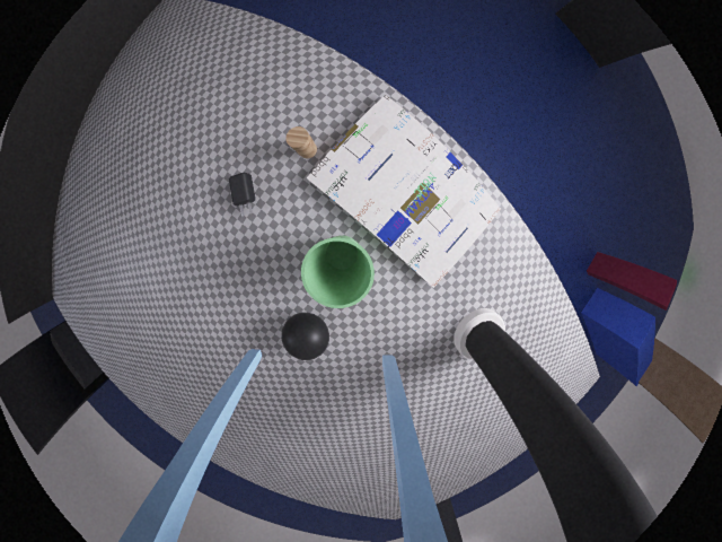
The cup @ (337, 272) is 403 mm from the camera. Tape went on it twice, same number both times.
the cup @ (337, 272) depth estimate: 403 mm
